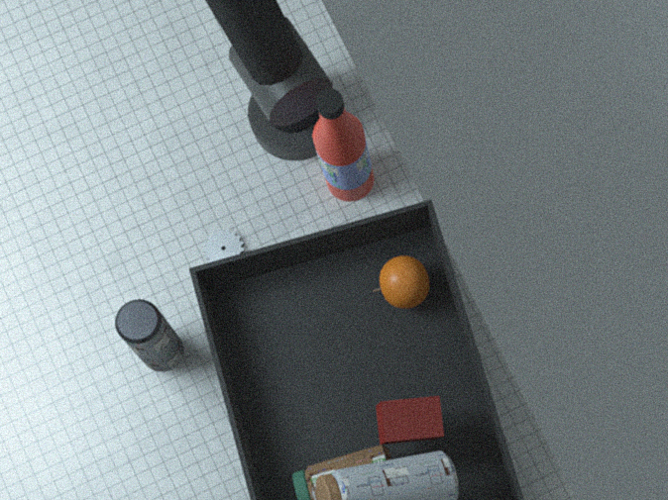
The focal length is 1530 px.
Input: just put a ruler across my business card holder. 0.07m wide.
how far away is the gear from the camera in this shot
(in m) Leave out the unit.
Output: 1.89
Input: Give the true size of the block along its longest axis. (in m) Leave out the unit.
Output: 0.07
